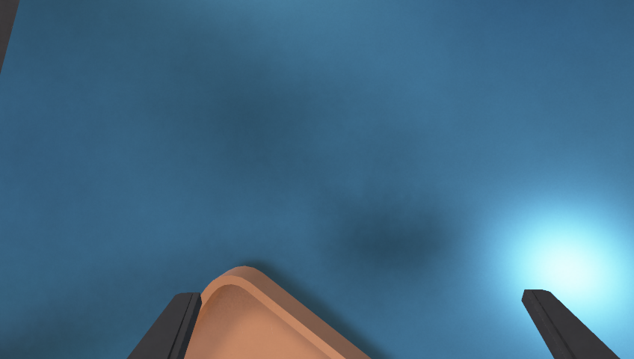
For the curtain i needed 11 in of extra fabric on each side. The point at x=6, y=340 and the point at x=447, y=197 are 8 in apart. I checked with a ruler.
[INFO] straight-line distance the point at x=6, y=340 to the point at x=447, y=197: 8 in
